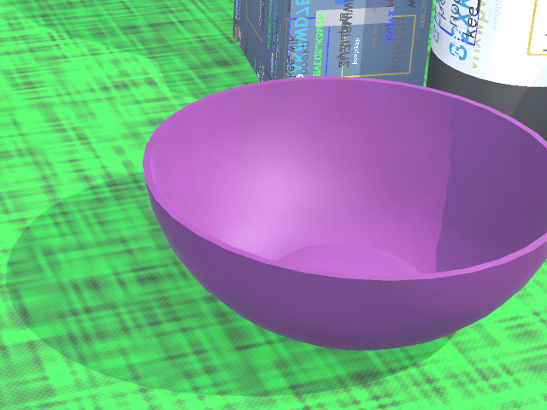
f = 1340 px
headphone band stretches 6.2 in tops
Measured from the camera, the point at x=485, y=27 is 25 in away.
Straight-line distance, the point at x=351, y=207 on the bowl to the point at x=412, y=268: 1.8 in.
